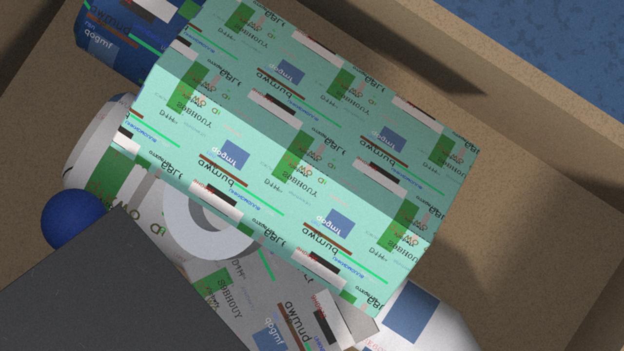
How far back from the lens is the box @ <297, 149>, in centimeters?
106.5 cm

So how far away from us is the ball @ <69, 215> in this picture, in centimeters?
119.1 cm

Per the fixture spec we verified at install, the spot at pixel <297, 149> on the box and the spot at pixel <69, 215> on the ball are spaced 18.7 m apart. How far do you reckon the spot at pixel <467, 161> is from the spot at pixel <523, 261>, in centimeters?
17.3 cm

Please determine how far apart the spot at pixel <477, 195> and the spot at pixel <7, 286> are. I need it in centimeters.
35.1 cm

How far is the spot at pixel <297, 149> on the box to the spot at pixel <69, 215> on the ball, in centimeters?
About 18.7 cm, going by the photo. Is 18.7 m a typo?

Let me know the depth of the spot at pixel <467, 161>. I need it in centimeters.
112.1 cm

